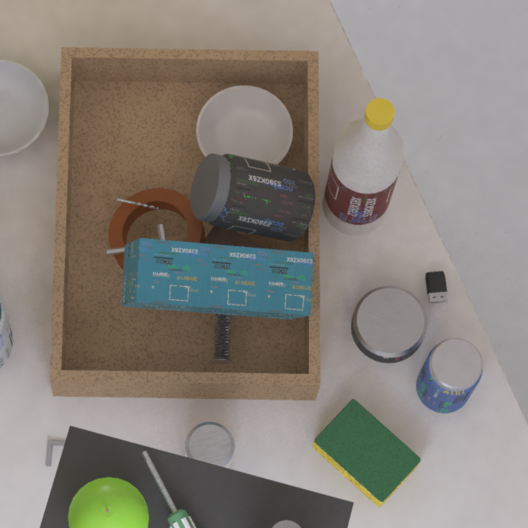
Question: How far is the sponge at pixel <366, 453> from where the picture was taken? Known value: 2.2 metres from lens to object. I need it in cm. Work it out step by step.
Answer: Distance from the camera = 220.0 cm, as given
So the depth is 220.0 cm.
